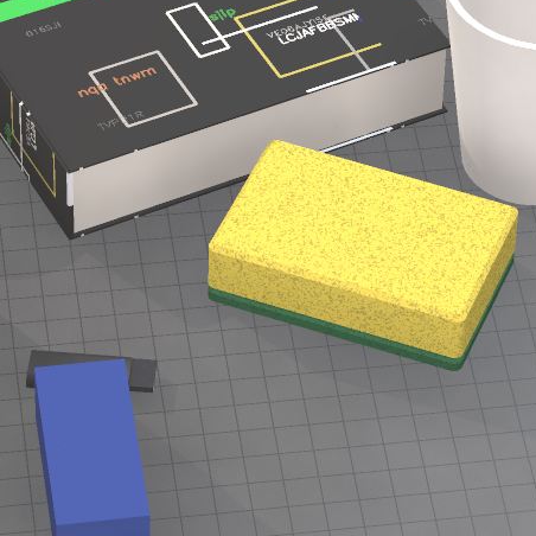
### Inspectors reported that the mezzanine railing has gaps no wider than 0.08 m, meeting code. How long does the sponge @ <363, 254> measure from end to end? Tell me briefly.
around 0.11 m

